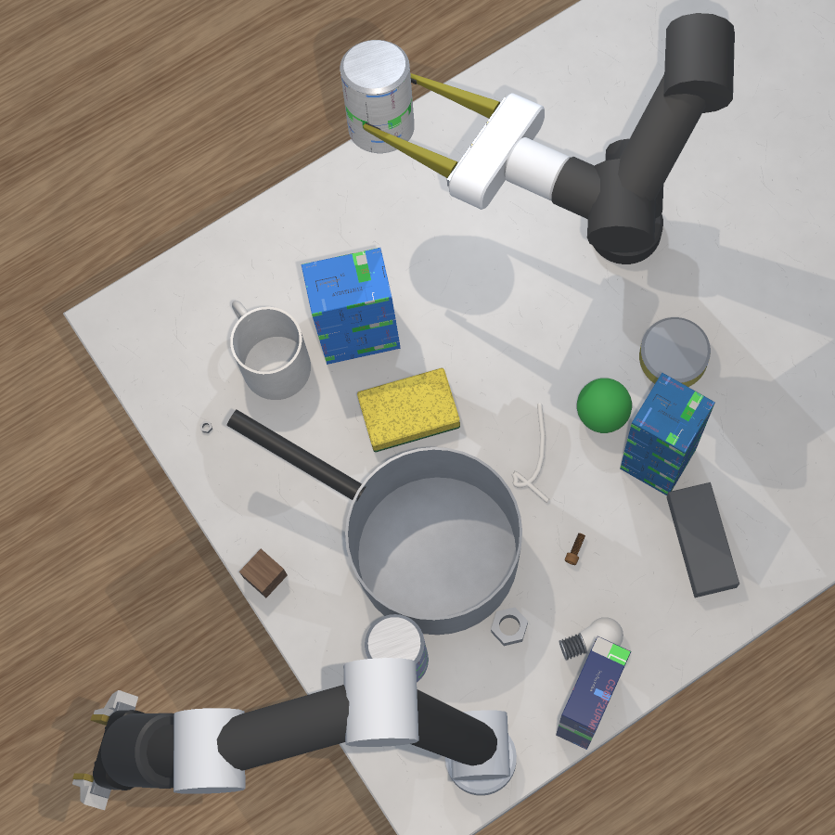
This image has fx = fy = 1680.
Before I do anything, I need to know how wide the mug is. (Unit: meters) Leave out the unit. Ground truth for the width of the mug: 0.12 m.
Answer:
0.12
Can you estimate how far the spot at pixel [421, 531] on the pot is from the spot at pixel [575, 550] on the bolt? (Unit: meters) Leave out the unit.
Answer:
0.26
